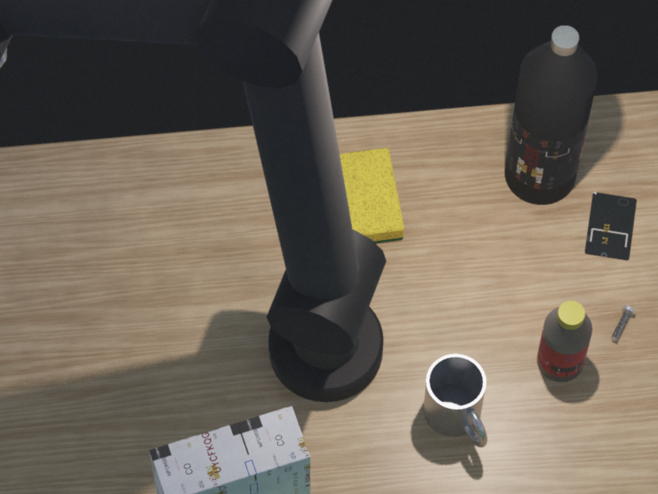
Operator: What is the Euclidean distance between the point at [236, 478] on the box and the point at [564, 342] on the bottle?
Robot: About 44 cm.
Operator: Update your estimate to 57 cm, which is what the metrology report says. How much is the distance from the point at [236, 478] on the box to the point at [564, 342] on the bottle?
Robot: 57 cm.
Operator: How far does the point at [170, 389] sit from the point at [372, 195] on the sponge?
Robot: About 45 cm.
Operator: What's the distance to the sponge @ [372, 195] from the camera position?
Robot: About 360 cm.
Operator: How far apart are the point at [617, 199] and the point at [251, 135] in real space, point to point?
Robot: About 60 cm.
